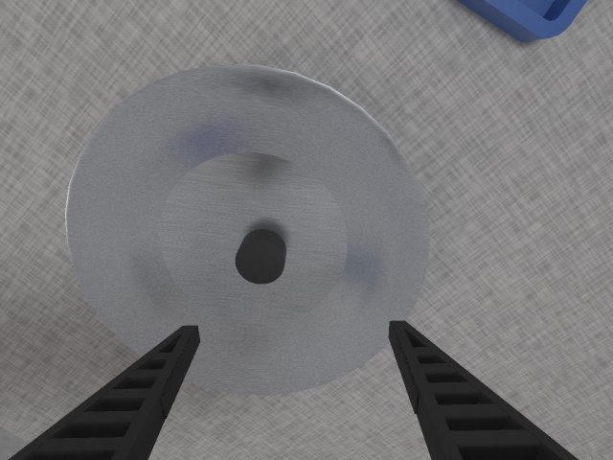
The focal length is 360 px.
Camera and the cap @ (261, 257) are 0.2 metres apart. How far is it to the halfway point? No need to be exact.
0.1 metres
